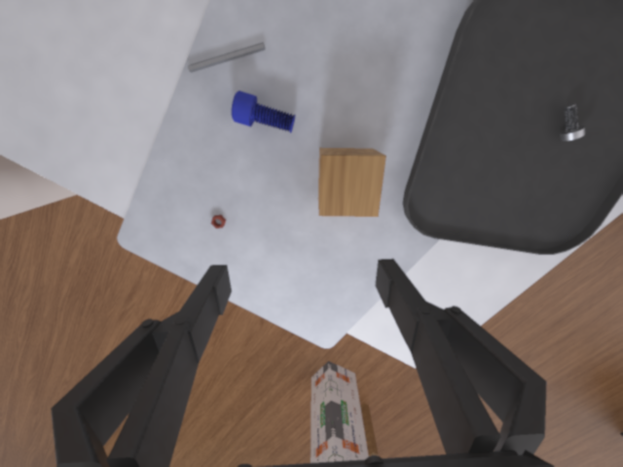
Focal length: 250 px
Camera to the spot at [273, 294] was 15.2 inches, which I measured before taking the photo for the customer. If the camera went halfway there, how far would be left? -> 7.6 inches
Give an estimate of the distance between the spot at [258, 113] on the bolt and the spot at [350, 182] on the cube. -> ~4.7 inches
